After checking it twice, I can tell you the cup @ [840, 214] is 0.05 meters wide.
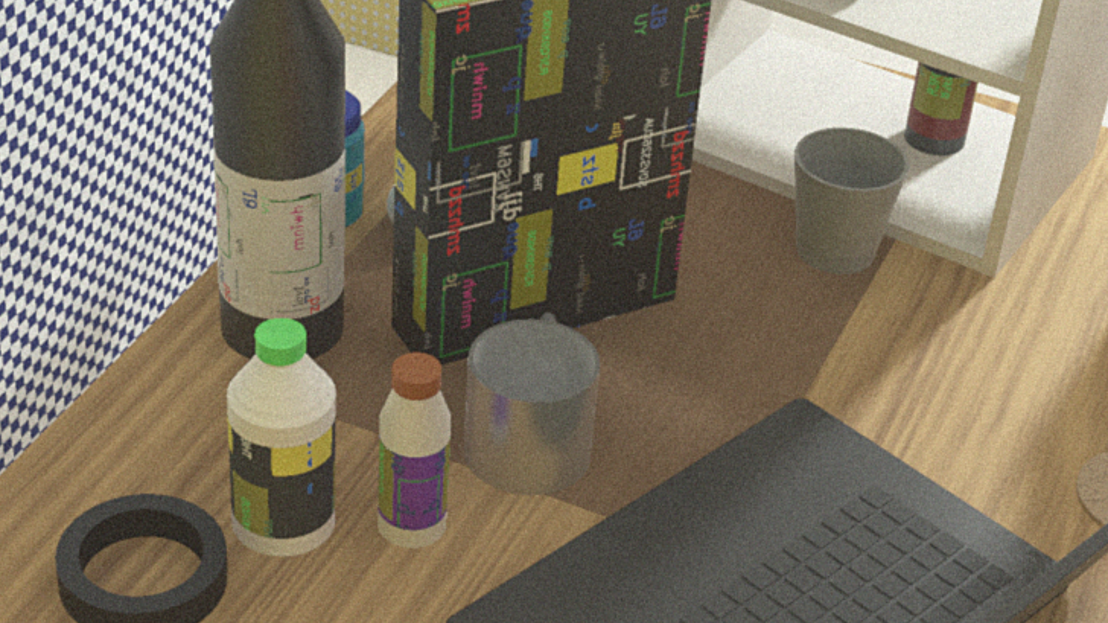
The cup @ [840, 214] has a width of 0.05 meters.
